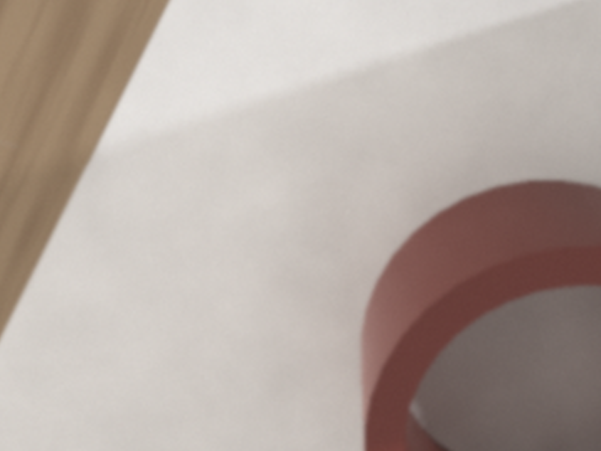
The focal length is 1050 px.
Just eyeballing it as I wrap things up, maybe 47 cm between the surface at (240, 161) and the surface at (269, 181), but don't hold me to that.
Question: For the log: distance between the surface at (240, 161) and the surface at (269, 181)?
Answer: Close to 0.9 cm.

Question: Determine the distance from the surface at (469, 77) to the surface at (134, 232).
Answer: Roughly 9.4 cm in a straight line.

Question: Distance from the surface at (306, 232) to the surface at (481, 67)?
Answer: Estimated: 6.1 cm.

